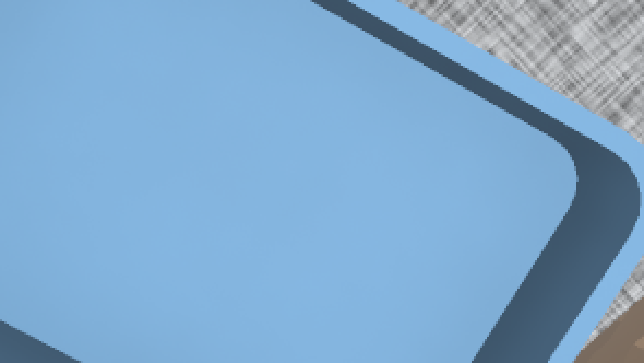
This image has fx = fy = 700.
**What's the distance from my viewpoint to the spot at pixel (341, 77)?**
250mm

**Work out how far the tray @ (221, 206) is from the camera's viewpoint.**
251mm

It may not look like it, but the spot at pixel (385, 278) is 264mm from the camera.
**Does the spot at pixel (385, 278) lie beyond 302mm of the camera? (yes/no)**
no

